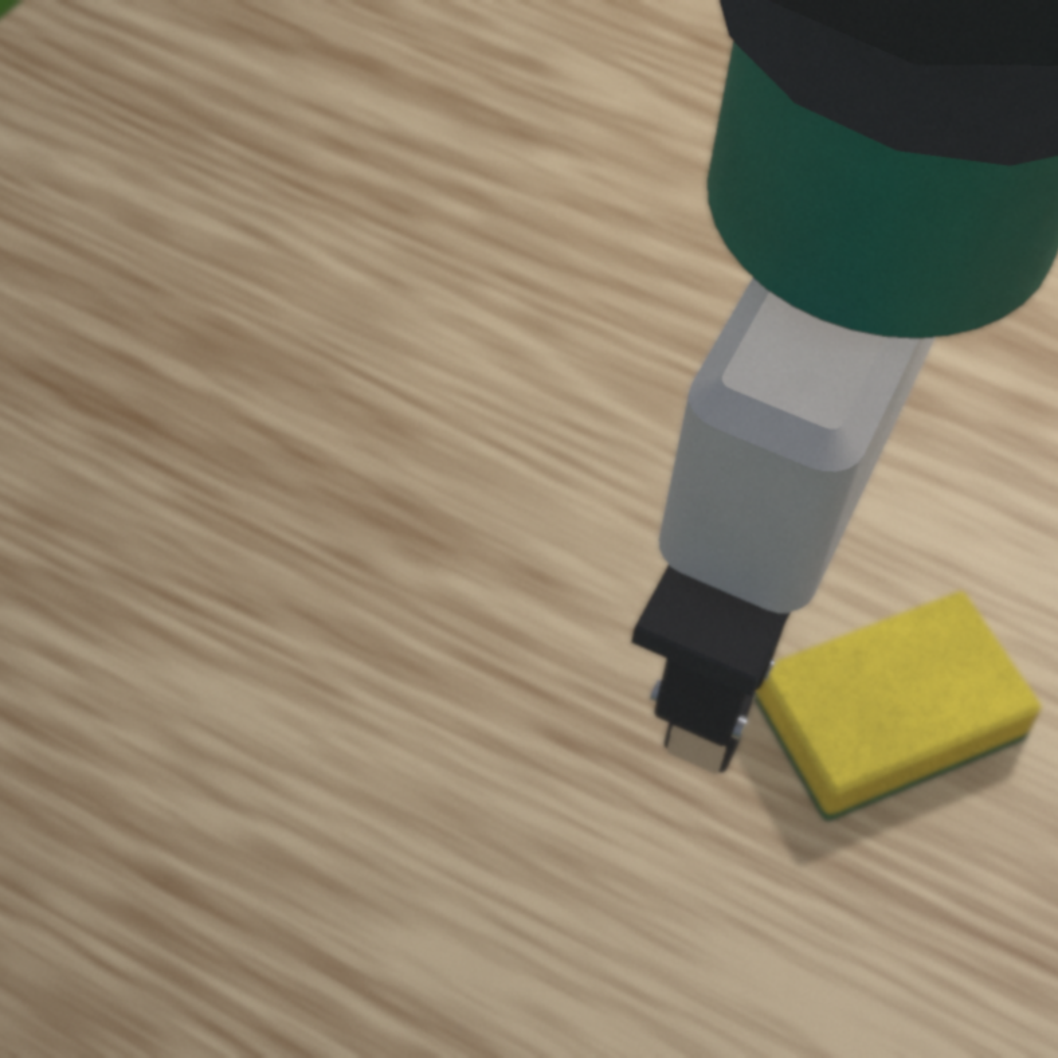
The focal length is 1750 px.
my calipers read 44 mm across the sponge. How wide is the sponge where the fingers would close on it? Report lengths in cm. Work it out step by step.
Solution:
Actual span = 4.4 cm (as stated)
So the width is 4.4 cm.
